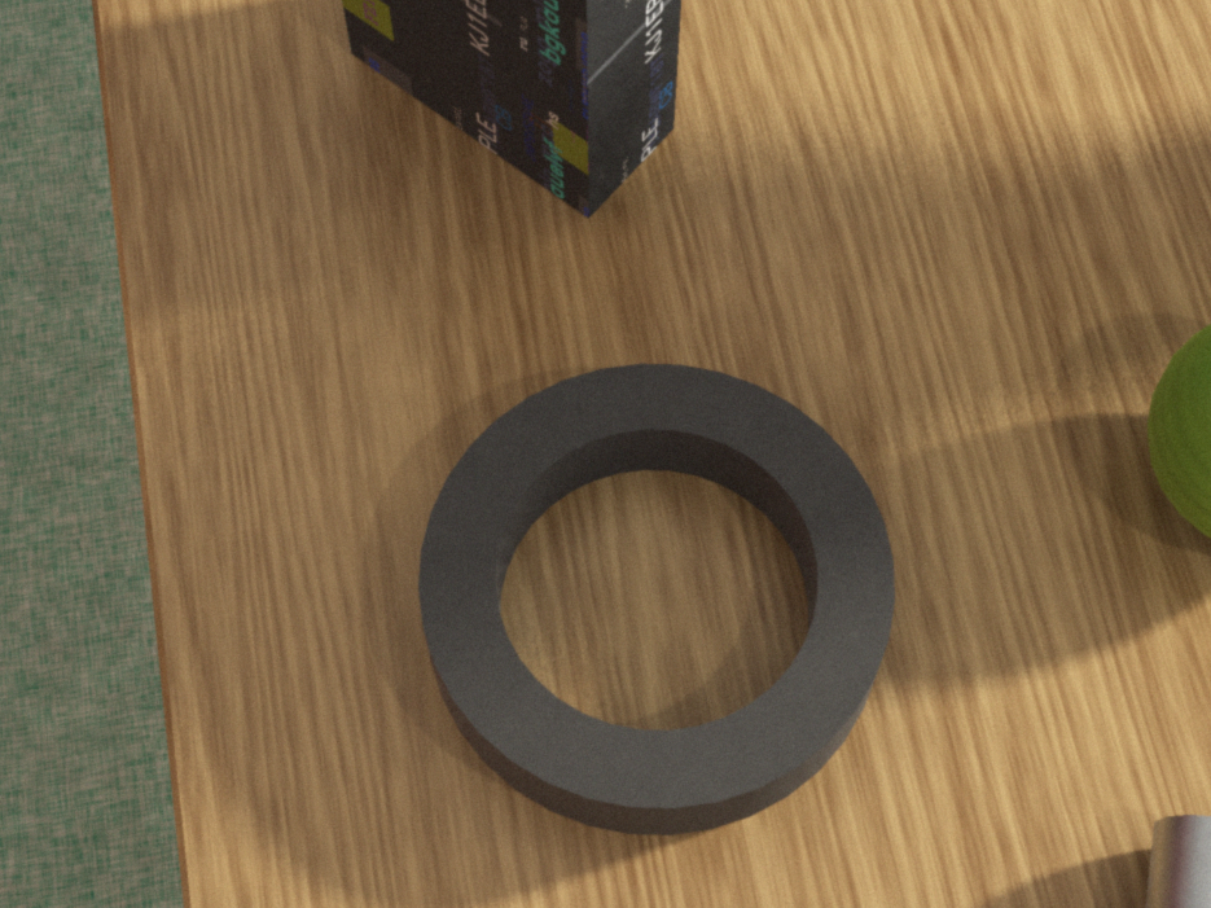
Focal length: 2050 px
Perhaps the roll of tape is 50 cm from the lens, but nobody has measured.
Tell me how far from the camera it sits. 50.2 cm
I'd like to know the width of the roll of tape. 11.1 cm
